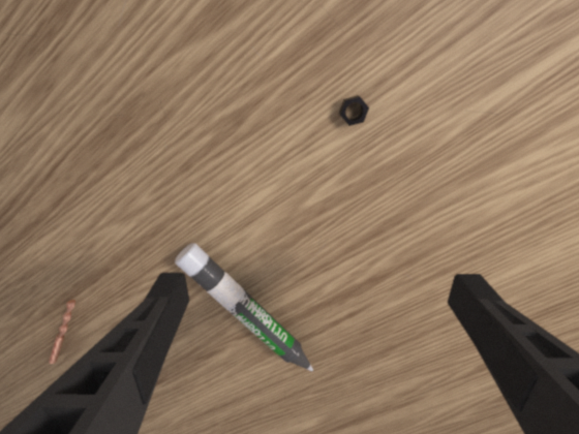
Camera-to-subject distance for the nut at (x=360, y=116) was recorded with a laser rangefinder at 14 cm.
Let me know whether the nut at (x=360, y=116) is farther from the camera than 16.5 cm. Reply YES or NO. NO
